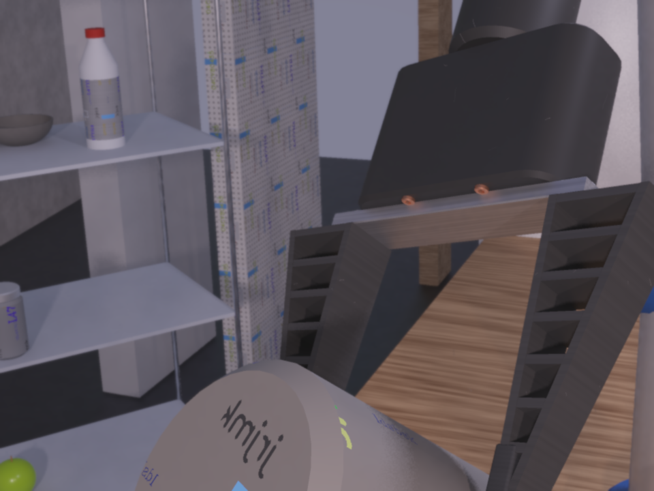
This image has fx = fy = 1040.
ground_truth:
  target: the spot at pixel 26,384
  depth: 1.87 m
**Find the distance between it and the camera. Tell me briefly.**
Based on your figure, 1.87 m.

